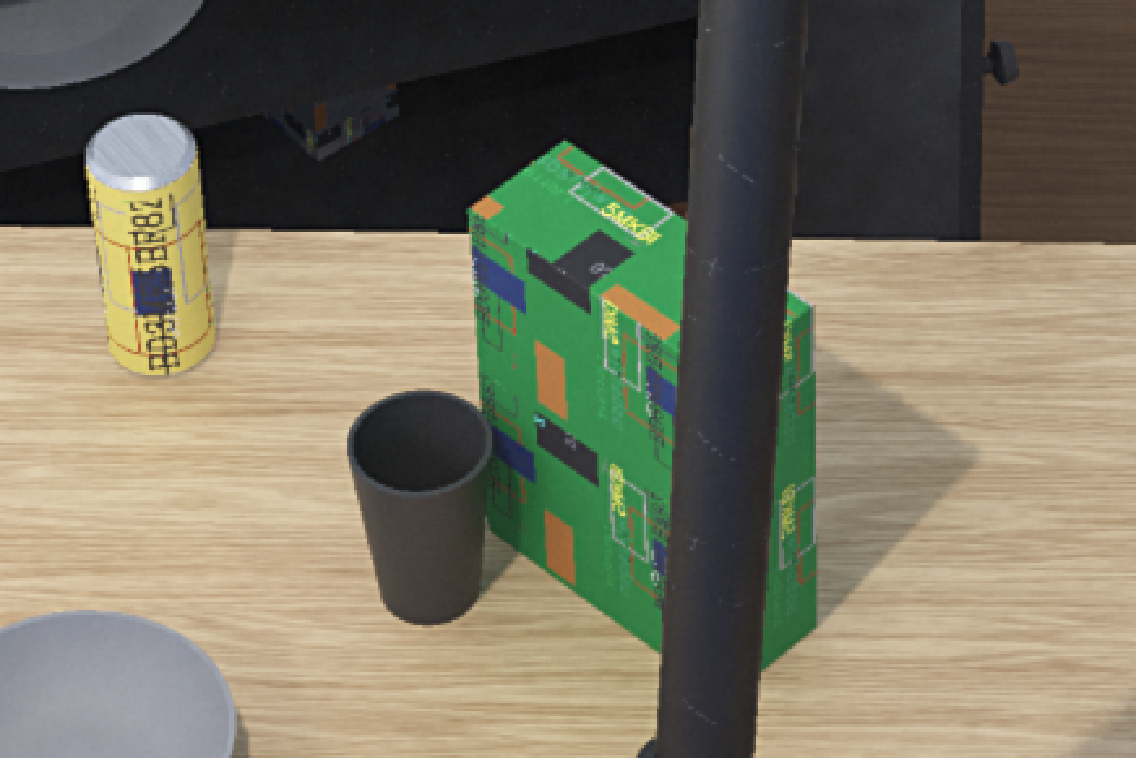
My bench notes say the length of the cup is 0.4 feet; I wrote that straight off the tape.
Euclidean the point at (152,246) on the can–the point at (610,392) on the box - 1 foot
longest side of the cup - 0.4 feet
